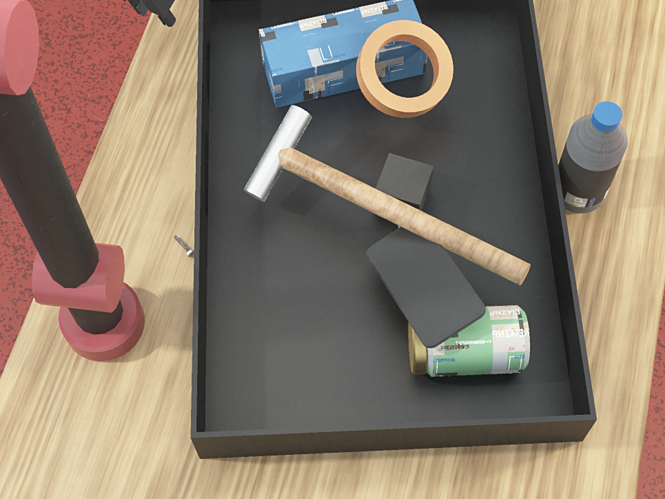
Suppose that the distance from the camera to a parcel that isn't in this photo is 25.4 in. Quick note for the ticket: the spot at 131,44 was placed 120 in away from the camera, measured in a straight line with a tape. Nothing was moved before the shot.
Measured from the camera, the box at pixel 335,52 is 63.1 in away.
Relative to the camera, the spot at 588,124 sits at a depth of 56.7 in.
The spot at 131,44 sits 120 in from the camera.
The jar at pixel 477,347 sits 55 in from the camera.
